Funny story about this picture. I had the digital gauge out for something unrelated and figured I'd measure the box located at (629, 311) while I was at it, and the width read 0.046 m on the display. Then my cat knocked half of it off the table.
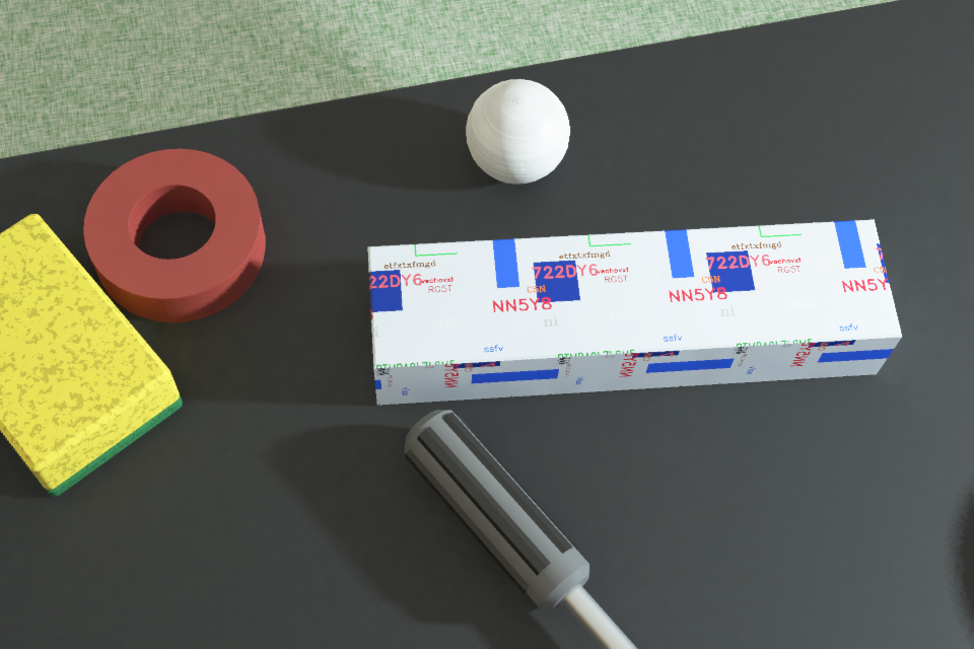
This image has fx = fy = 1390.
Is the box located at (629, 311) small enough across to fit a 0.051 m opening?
Yes
